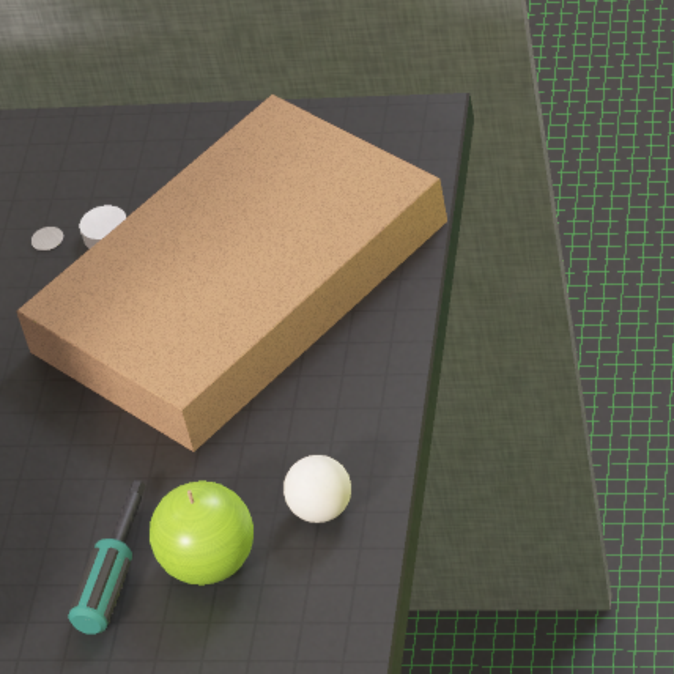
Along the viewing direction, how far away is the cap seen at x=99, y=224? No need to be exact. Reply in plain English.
The camera is separated from the cap seen at x=99, y=224 by 2.1 m.
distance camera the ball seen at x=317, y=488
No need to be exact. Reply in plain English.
In camera coordinates, the ball seen at x=317, y=488 has a depth of 1.8 m.
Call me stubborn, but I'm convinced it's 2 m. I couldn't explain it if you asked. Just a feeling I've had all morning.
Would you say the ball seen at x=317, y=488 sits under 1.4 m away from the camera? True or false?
false
